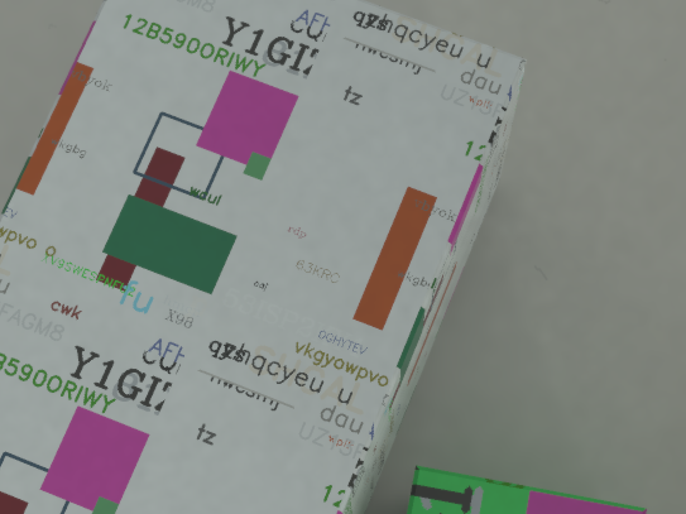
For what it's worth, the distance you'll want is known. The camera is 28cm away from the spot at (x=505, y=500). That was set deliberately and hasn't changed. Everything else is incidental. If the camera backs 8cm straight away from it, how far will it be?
That would be 36cm.
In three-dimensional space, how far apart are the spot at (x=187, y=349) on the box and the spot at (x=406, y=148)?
Straight line: 5.1cm.
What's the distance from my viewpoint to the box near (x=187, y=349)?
The depth is 26.4cm.
